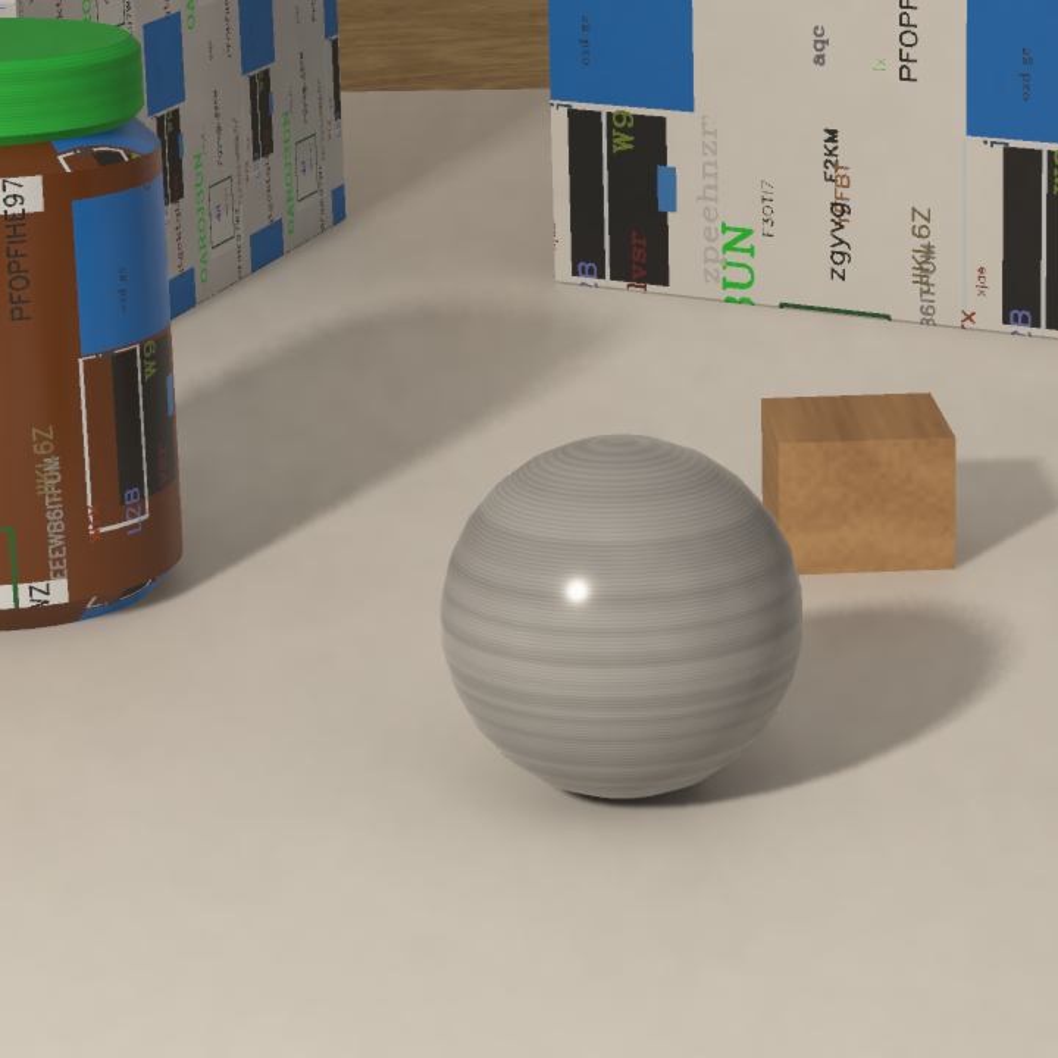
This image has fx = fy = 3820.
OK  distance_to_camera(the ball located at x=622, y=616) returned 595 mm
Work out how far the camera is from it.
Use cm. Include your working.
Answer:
Depth ≈ 59.5 cm, as given
Answer: 59.5 cm
